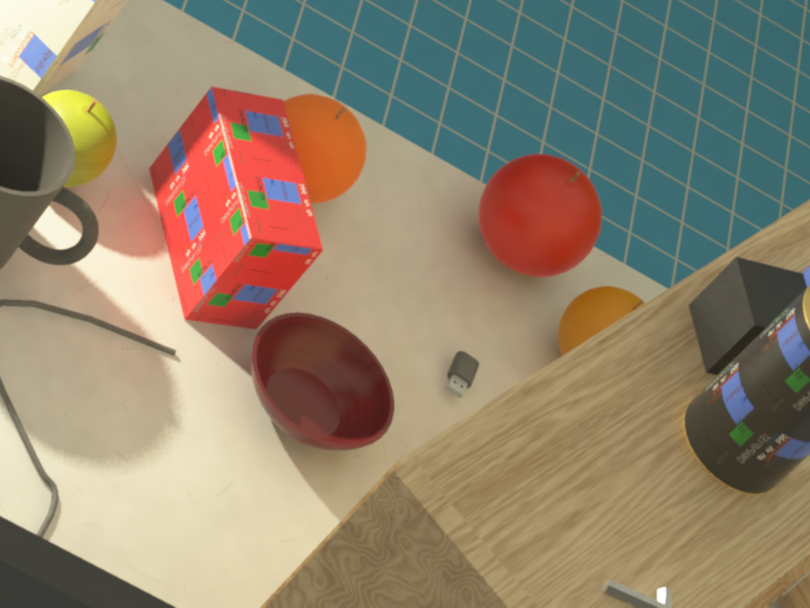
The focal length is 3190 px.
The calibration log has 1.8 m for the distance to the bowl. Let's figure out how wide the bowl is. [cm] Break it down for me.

Distance from the camera = 180.0 cm, as given
Endpoints: (262, 326), (376, 440)
Size in the image = sqrt((376 - 262)^2 + (440 - 326)^2) = 161 px
Physical size = distance from the camera * size in the image / focal length = 180.0 * 161 / 3190 = 9.1 cm
